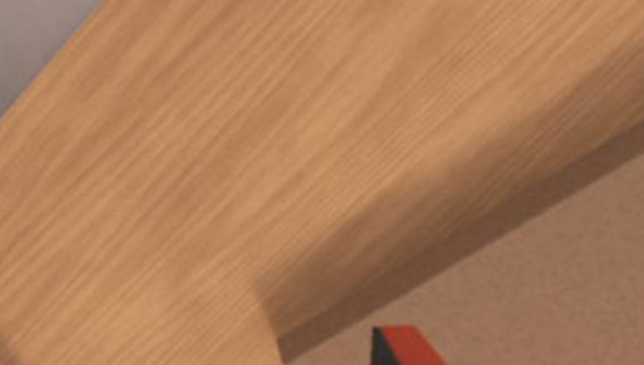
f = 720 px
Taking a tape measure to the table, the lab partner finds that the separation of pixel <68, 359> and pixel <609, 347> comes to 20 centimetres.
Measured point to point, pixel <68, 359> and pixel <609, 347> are 20 centimetres apart.
